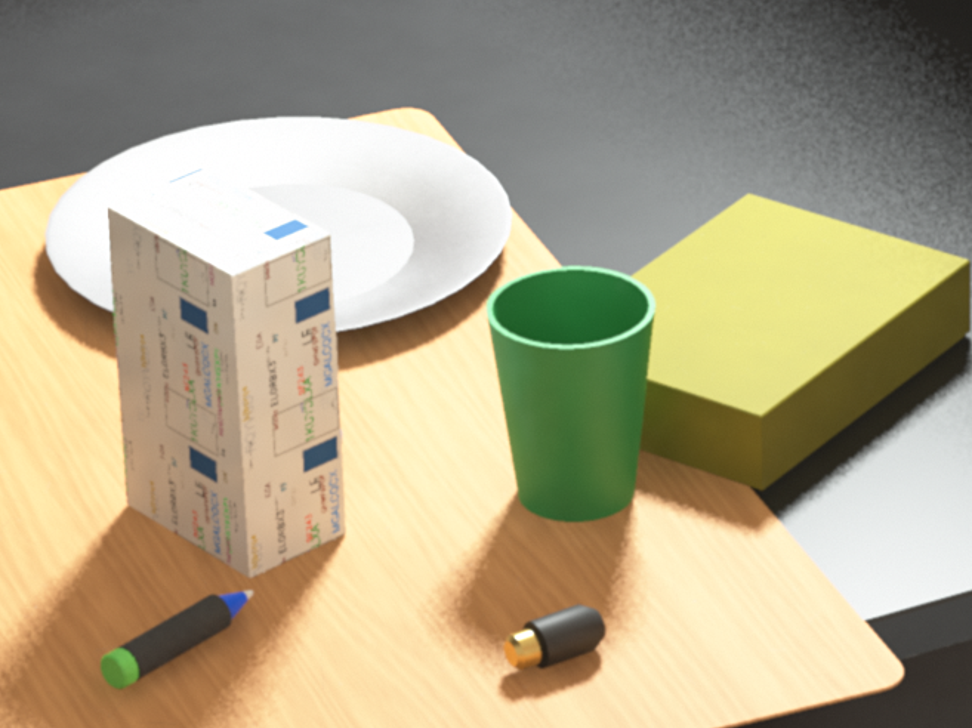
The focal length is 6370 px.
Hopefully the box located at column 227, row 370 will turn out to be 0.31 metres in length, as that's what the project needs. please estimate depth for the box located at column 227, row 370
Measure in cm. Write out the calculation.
True span ≈ 19.6 cm
Edges: (215, 172), (242, 572)
Span in the image = √((242 - 215)² + (572 - 172)²) = 401 px
Distance = focal length · true span / span in the image = 6370 · 19.6 / 401 = 311.4 cm
